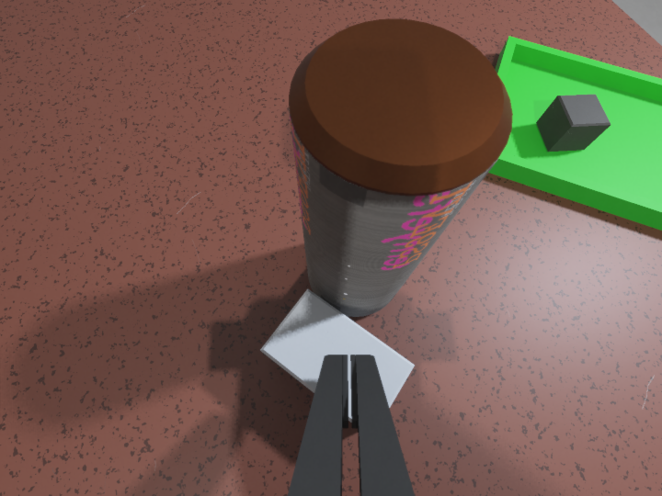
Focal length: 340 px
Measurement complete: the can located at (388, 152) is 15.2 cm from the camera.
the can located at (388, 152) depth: 15.2 cm
